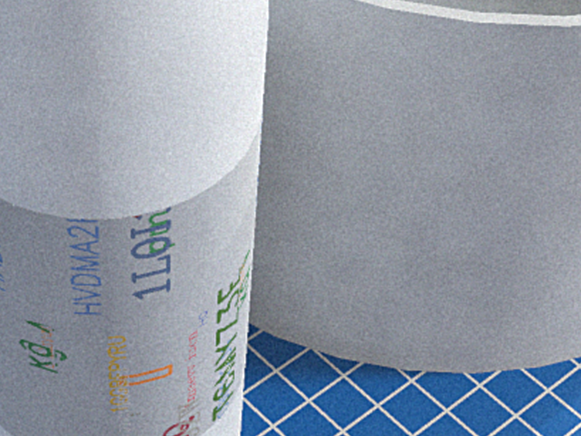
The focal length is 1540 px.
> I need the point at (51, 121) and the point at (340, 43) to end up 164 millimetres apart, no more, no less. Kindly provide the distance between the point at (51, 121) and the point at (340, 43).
87 millimetres.
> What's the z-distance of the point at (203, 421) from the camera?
319 millimetres.
